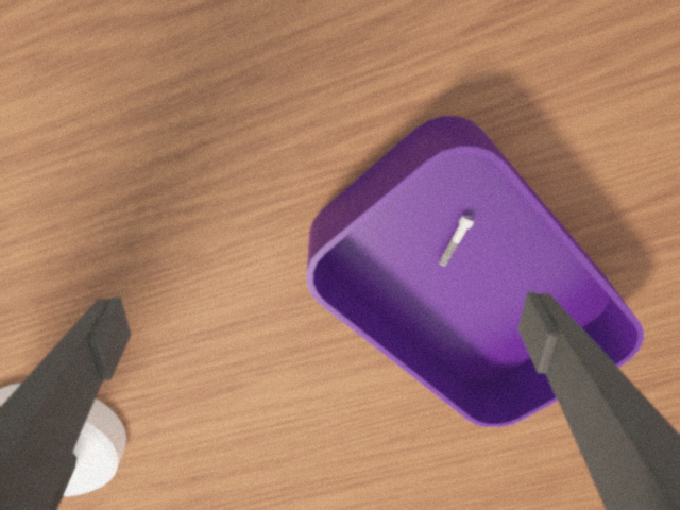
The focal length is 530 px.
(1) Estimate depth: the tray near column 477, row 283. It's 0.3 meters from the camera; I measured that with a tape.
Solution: 0.3 meters
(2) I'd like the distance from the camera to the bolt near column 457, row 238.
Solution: ~0.277 meters
